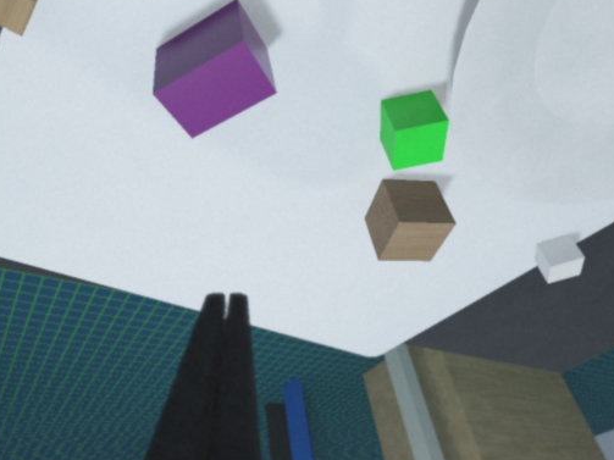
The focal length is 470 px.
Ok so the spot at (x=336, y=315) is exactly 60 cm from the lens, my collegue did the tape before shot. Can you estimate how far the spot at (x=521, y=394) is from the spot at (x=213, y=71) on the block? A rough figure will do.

Approximately 288 cm

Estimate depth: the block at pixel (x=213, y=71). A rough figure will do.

Approximately 26 cm

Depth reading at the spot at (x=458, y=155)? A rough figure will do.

Approximately 42 cm

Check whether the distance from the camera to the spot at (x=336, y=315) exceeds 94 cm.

No

